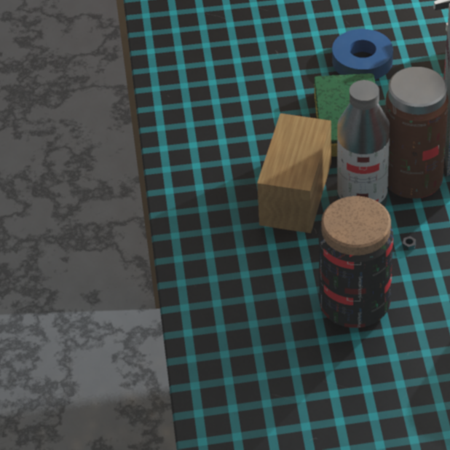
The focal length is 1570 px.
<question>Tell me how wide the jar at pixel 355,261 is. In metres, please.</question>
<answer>0.07</answer>
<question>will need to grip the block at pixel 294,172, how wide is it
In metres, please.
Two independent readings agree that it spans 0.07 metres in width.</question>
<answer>0.07</answer>
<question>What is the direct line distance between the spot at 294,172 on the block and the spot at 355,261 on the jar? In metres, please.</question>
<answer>0.17</answer>
